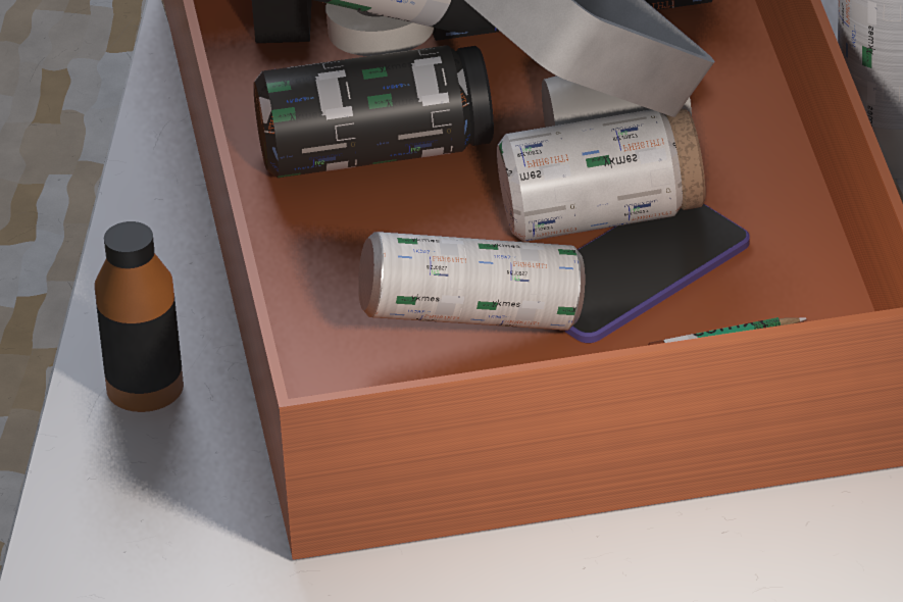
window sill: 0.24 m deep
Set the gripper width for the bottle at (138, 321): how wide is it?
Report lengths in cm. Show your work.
Distance ≈ 308.9 cm
Edge pixels: (98, 321), (176, 312)
Size in pixels = √((176 - 98)² + (321 - 312)²) = 79 px
Focal length ≈ 5040 px
True size = distance × size in pixels / focal length = 308.9 × 79 / 5040 = 4.8 cm
